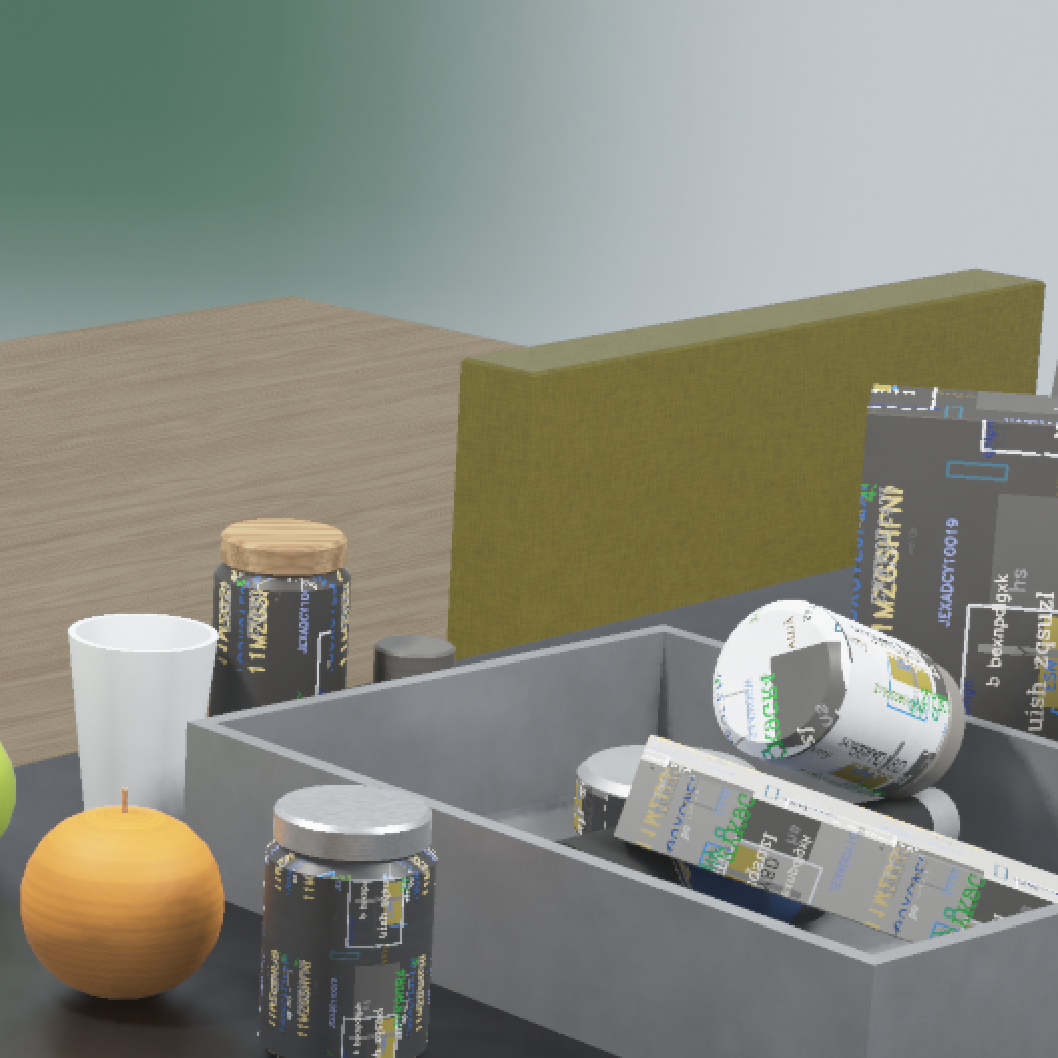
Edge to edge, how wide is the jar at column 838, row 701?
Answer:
0.2ft
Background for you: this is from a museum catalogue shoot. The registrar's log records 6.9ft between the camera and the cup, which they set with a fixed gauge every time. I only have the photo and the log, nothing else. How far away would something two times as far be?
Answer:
13.8ft
